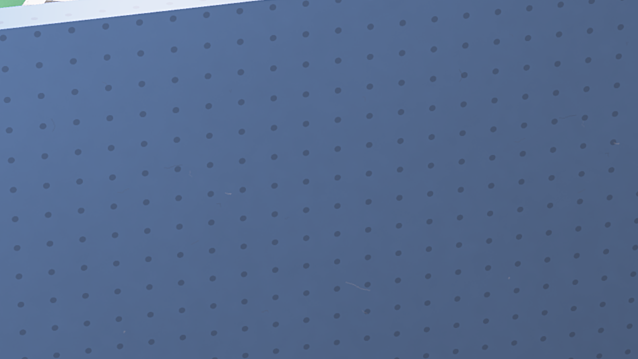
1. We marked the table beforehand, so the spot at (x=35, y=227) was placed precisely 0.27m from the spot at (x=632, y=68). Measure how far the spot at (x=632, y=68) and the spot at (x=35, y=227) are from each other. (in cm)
27
